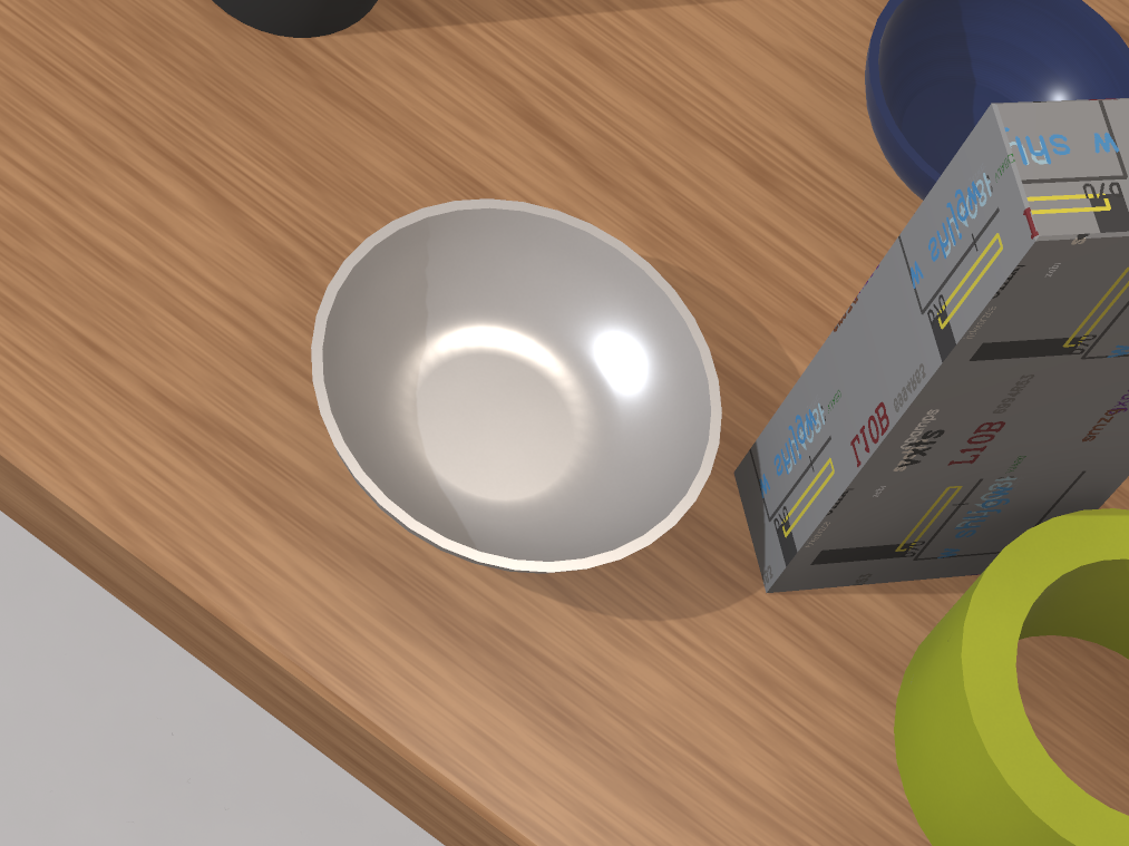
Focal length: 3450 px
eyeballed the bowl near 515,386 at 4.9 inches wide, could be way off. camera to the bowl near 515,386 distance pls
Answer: 37.2 inches
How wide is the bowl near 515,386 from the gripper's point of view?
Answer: 4.4 inches
